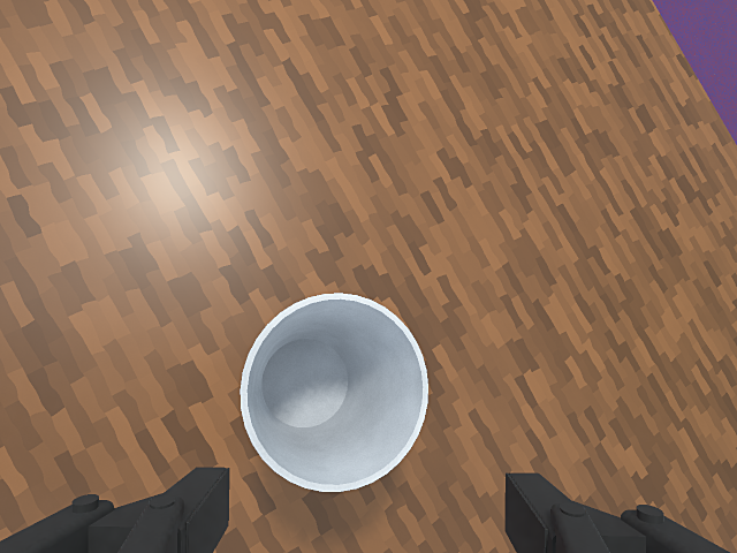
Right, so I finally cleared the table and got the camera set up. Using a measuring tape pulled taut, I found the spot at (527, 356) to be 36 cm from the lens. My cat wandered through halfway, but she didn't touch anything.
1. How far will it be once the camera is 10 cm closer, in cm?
26 cm
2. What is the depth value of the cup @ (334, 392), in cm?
30.5 cm
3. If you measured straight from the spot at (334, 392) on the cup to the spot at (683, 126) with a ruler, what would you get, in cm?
44.5 cm
